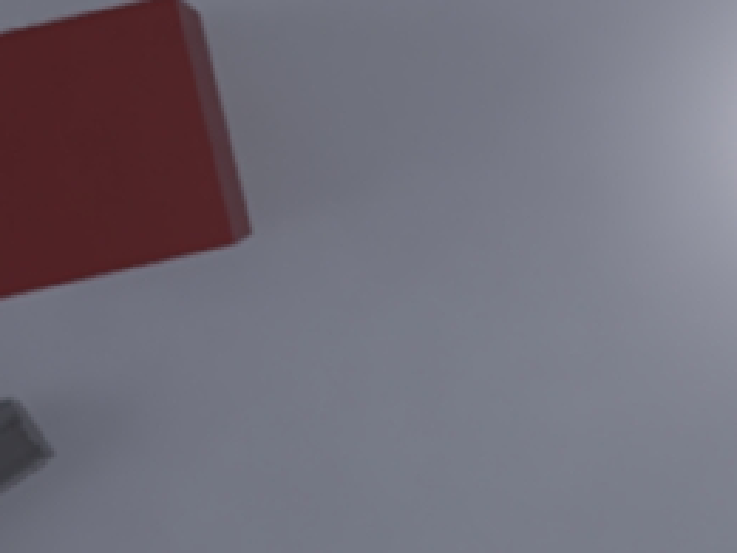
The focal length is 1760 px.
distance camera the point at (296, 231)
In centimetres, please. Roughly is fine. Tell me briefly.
The point at (296, 231) is at a depth of 30cm.

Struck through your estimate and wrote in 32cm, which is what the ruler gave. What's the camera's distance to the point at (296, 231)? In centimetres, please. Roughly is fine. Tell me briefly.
Relative to the camera, the point at (296, 231) sits at a depth of 32cm.

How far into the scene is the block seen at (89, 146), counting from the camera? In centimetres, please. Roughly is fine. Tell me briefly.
In camera coordinates, the block seen at (89, 146) has a depth of 28cm.

